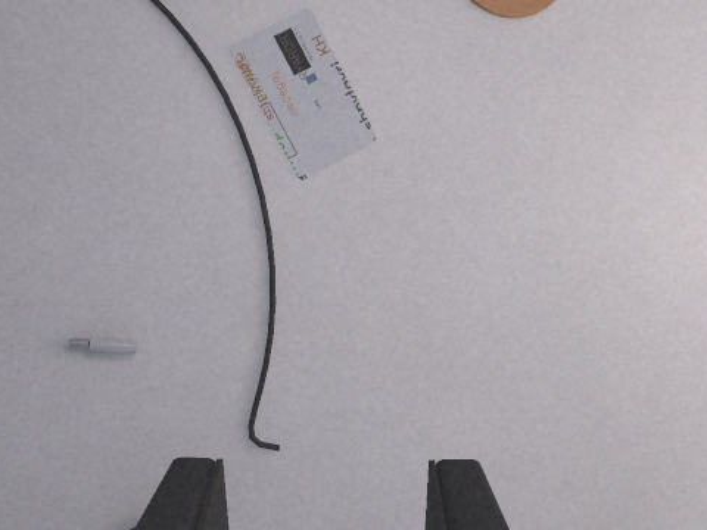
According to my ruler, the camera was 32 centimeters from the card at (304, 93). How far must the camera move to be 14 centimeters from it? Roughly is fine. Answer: 18 centimeters
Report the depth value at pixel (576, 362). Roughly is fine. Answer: ~36 centimeters
